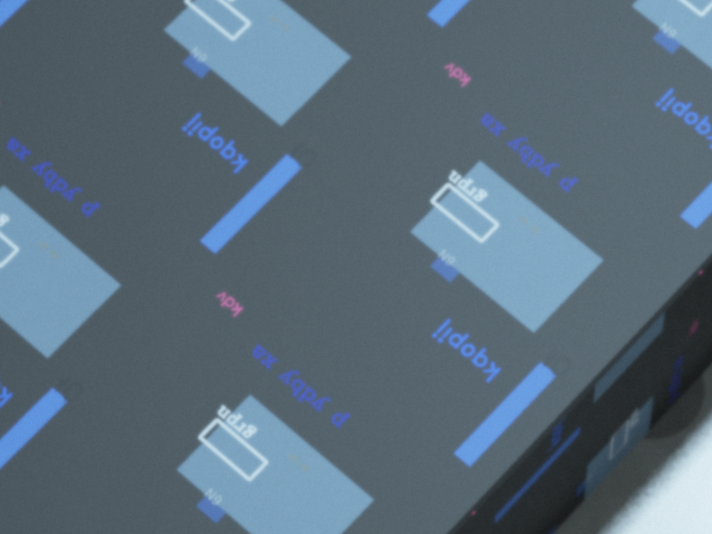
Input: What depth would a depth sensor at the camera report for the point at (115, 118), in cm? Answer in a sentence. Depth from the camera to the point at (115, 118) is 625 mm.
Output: Relative to the camera, the point at (115, 118) sits at a depth of 62.5 cm.
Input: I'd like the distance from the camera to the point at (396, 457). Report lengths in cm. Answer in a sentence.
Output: The distance from the camera to the point at (396, 457) is 60 cm.
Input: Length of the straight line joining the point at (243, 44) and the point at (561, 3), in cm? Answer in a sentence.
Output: The segment joining the point at (243, 44) and the point at (561, 3) has a length of 5.4 cm.
